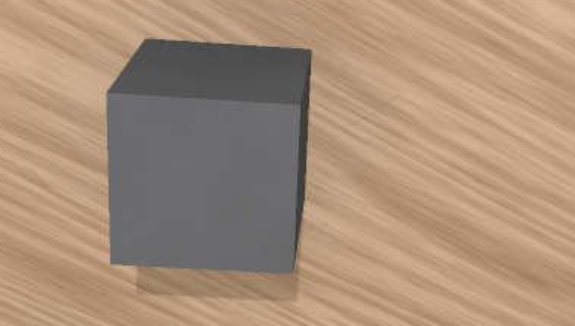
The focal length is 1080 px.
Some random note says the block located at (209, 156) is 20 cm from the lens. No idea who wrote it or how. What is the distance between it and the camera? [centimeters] 24.7
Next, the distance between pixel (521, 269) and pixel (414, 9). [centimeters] 8.1
